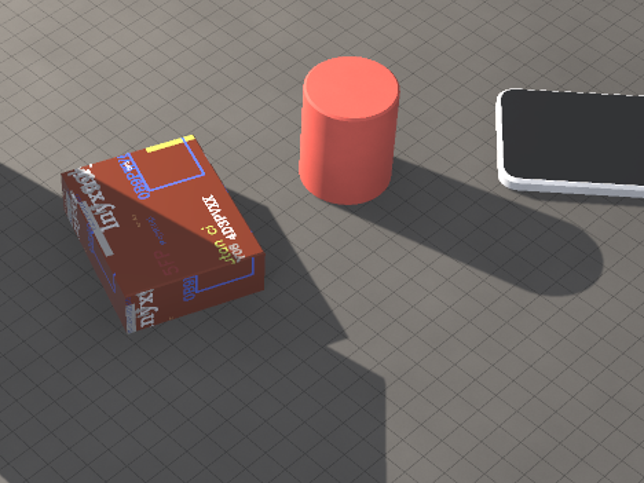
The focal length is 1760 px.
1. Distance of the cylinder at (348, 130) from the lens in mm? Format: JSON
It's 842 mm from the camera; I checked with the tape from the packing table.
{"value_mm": 842}
